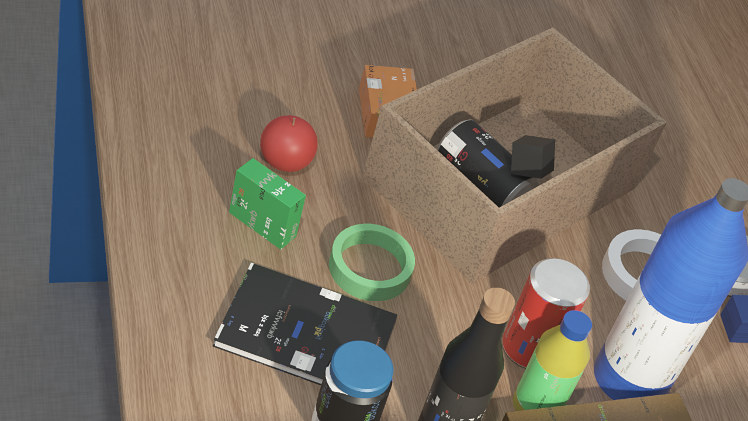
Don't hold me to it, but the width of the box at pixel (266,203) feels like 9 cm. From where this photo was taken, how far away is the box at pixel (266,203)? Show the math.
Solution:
Physical size ≈ 8.8 cm
Edge pixels: (234, 181), (298, 225)
Apparent size = √((298 − 234)² + (225 − 181)²) = 78 px
Focal length ≈ 1370 px
Depth = focal length × physical size / apparent size = 1370 × 8.8 / 78 = 154.6 cm
